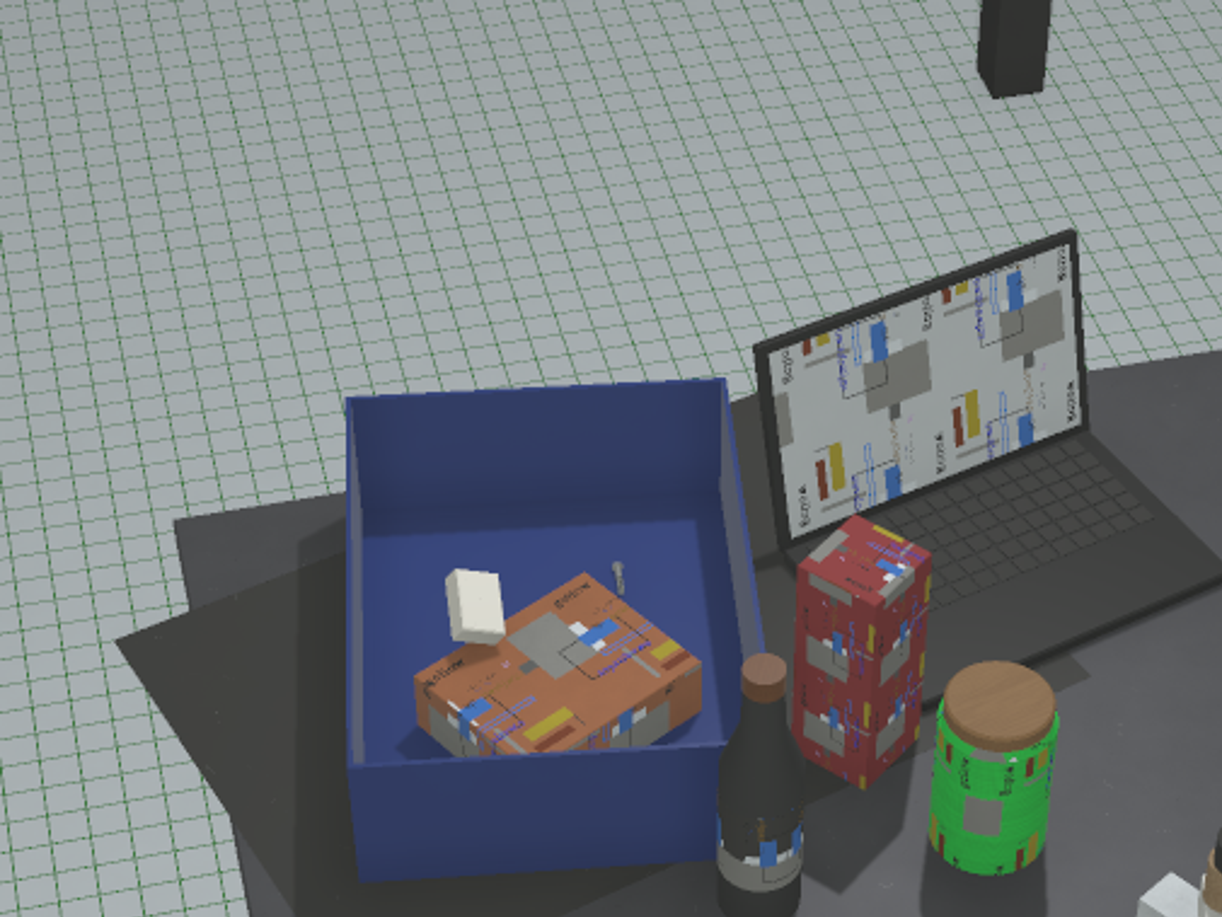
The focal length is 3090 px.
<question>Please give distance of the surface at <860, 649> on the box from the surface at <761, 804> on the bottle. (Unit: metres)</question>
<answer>around 0.16 m</answer>
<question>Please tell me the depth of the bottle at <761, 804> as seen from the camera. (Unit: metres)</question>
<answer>around 2.1 m</answer>
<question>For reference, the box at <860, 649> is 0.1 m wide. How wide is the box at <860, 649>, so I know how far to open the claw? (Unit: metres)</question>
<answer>0.1 m</answer>
